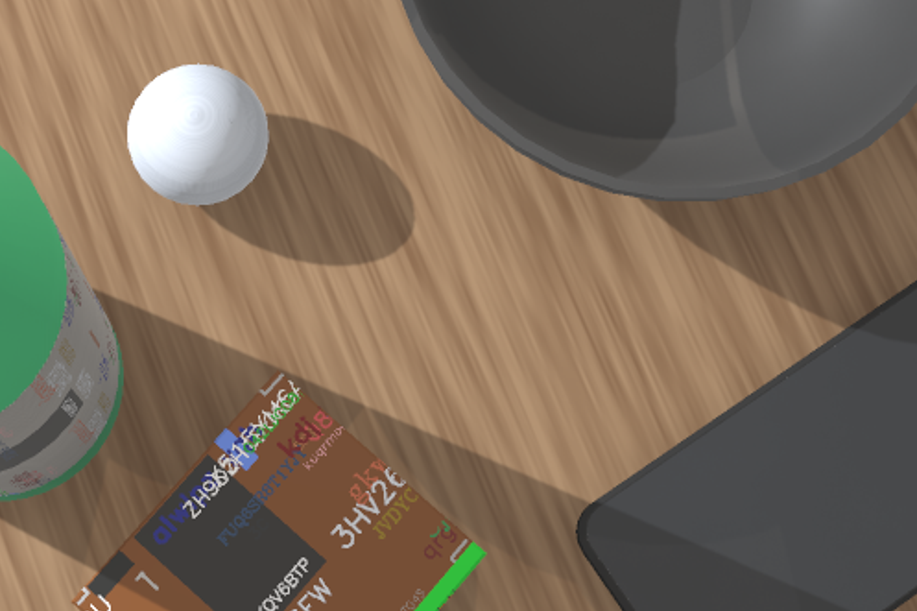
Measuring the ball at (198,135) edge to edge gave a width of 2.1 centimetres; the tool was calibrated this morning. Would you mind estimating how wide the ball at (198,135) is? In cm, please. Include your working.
Physical size = 2.1 cm (your figure)
There's nothing to calculate: the width is 2.1 cm.
